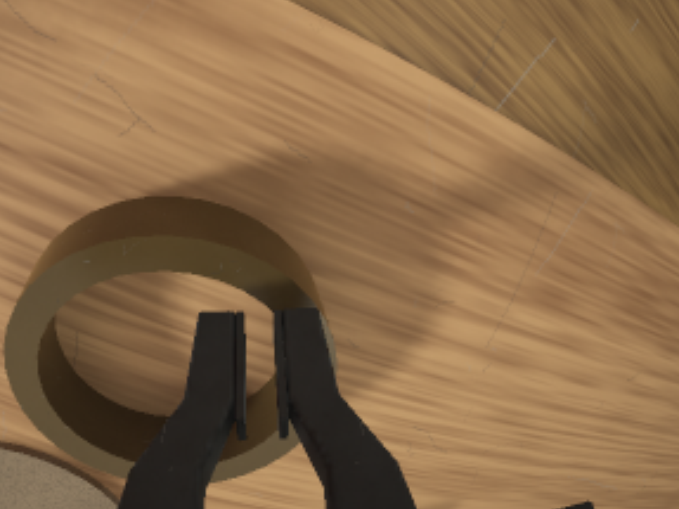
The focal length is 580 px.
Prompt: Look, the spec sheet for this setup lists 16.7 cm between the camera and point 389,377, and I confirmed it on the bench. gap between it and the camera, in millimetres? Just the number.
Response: 167

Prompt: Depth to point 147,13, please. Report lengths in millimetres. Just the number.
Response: 105

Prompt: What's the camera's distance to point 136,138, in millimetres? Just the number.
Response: 117

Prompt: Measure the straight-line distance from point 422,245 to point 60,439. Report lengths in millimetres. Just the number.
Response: 105

